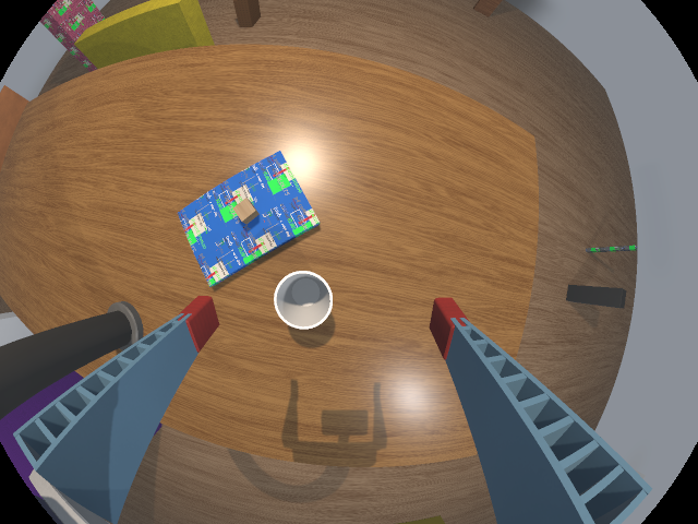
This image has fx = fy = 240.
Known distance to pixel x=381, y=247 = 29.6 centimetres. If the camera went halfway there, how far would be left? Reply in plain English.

Going by the figure you gave, it's 14.8 centimetres.

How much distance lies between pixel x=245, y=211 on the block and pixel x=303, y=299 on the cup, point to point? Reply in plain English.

Straight line: 12 centimetres.

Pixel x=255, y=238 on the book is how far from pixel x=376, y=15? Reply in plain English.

Straight line: 175.3 centimetres.

